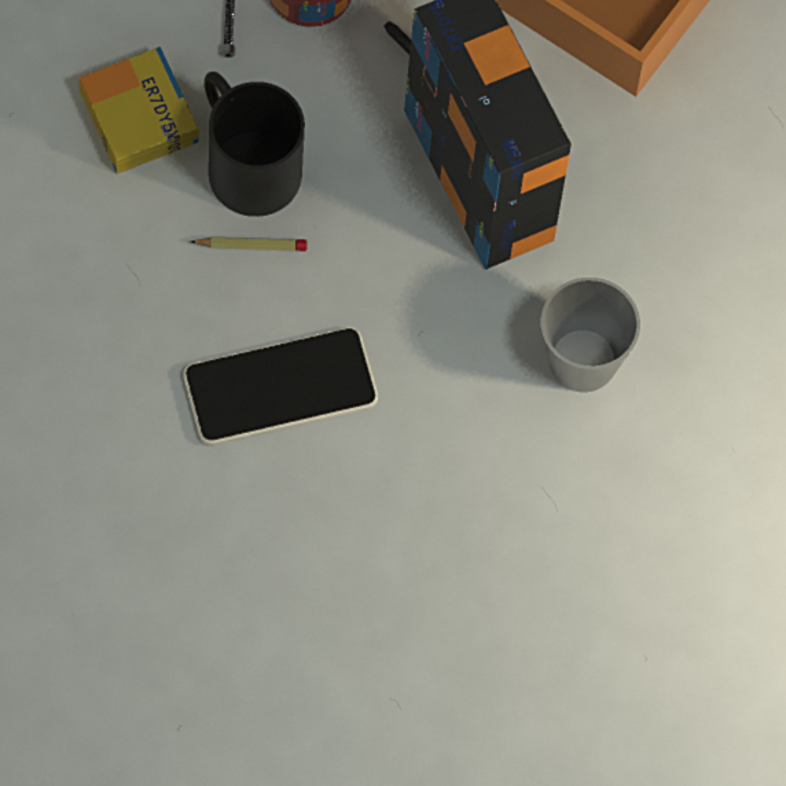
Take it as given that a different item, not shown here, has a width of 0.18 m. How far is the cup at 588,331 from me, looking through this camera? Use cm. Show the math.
True size ~ 8.1 cm
Endpoints: (543, 334), (638, 334)
Size in pixels = 638 - 543 = 95 px
Focal length ~ 5020 px
Depth = focal length * true size / size in pixels = 5020 * 8.1 / 95 = 428.0 cm
